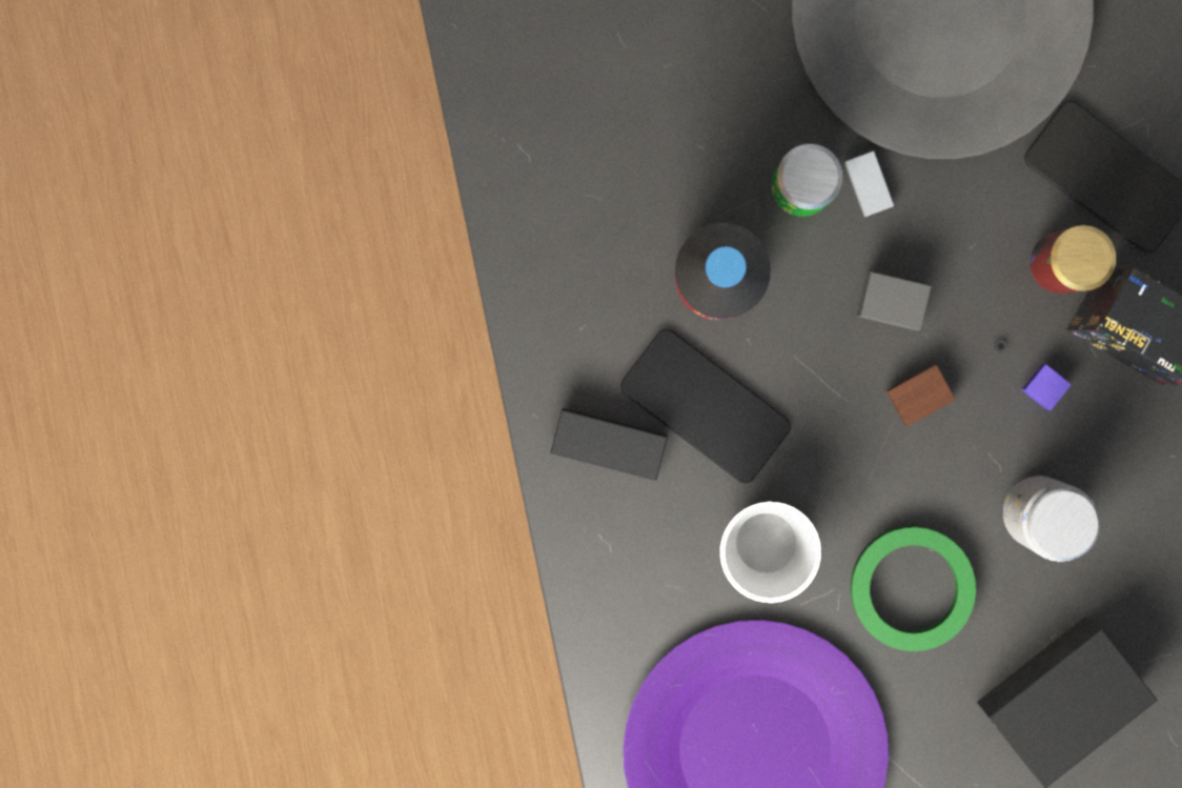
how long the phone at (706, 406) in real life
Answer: 14cm
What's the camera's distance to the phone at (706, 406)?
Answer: 225cm
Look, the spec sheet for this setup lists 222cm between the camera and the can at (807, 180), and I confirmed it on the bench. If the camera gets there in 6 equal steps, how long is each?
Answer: 37cm
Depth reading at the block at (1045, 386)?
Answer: 233cm
